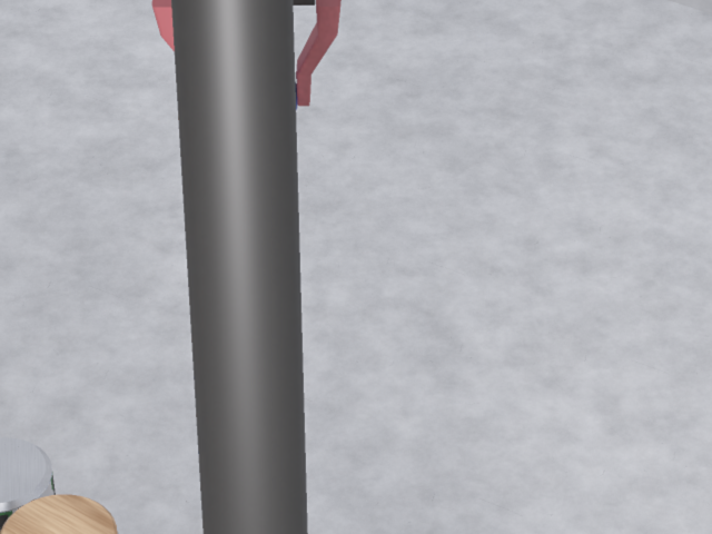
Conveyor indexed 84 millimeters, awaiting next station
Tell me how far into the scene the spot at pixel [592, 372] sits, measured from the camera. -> 3092 millimeters.
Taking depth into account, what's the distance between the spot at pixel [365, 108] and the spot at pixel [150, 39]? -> 438 millimeters.
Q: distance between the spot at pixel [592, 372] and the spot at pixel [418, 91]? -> 761 millimeters.
